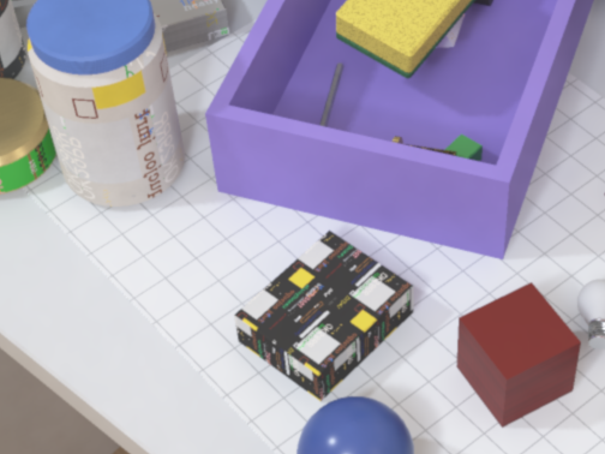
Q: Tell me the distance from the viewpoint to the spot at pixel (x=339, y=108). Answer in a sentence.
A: The camera sees the spot at pixel (x=339, y=108) at a depth of 101.9 centimetres.
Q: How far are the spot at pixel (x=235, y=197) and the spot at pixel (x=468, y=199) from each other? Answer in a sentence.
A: Measured point to point, the spot at pixel (x=235, y=197) and the spot at pixel (x=468, y=199) are 16.9 centimetres apart.
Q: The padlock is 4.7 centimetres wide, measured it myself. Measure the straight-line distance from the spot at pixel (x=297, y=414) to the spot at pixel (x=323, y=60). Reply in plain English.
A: Straight-line distance, the spot at pixel (x=297, y=414) to the spot at pixel (x=323, y=60): 30.2 centimetres.
